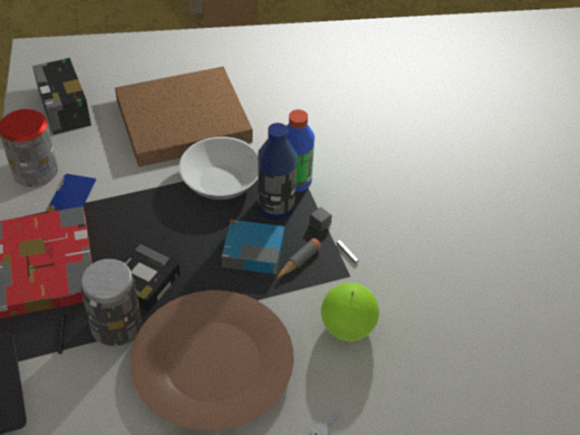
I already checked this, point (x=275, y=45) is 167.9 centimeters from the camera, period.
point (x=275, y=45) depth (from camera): 167.9 centimeters
